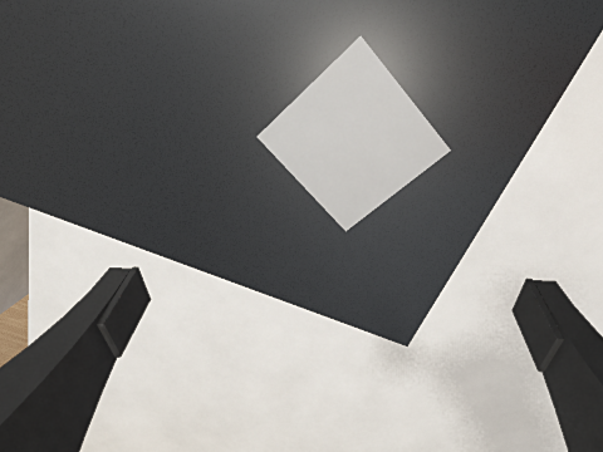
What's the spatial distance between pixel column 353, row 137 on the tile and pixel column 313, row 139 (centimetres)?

3

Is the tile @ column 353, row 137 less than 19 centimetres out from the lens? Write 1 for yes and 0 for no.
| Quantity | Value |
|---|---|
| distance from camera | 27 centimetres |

0

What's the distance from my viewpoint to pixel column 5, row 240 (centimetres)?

68

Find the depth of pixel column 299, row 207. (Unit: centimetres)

30

